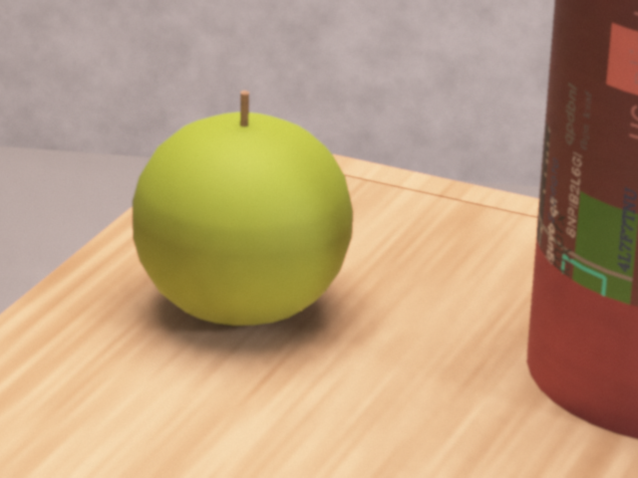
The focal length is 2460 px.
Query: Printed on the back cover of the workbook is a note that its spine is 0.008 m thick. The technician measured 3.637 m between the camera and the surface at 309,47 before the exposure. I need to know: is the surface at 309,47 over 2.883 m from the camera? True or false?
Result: True.
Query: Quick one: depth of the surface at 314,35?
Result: Roughly 3.628 m.
